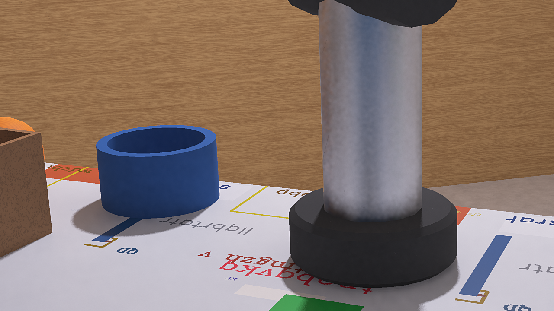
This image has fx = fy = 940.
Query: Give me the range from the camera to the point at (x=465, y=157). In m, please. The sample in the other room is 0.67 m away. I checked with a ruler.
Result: 3.71 m
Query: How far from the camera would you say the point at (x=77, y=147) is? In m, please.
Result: 3.37 m
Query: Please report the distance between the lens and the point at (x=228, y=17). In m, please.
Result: 3.36 m
